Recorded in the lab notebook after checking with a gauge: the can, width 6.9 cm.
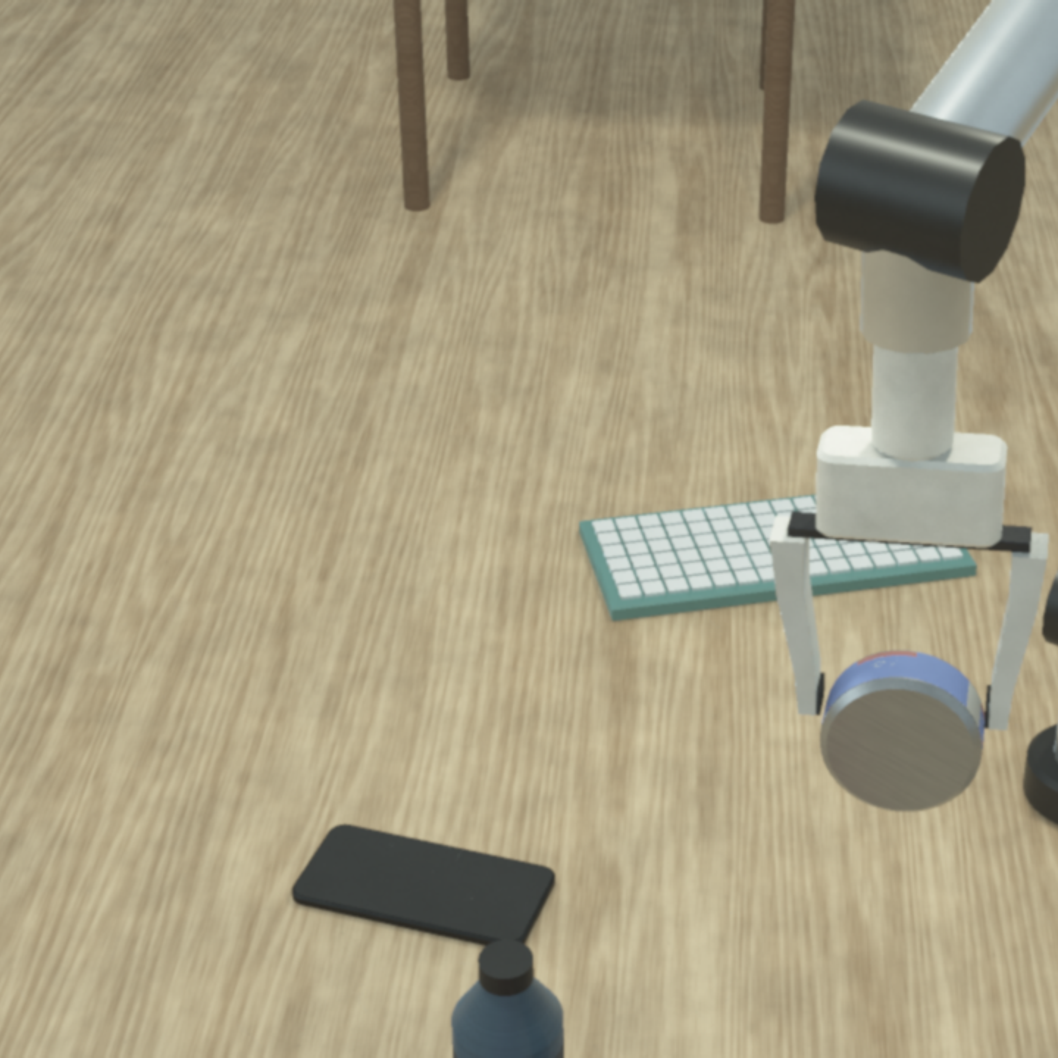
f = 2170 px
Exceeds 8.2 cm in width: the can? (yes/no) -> No.
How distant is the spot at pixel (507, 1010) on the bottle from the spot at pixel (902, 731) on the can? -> Around 22.1 cm.
